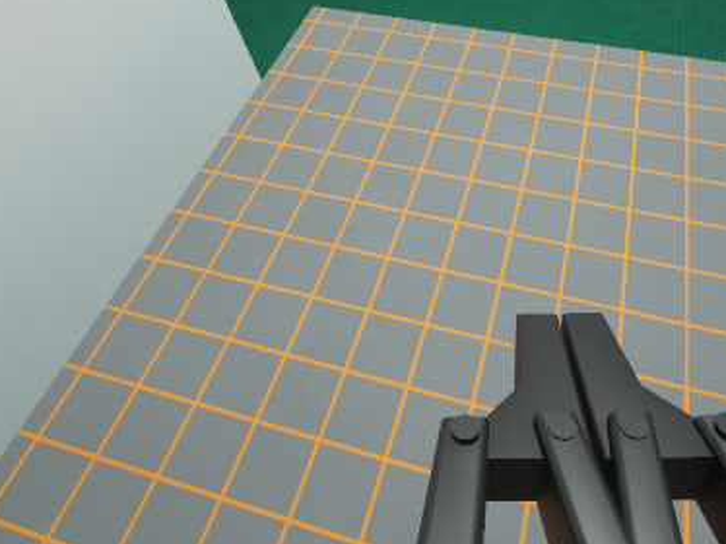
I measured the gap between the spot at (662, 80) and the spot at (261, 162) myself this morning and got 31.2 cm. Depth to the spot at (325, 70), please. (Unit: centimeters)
40 cm
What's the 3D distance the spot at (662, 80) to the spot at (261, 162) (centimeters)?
31.2 cm
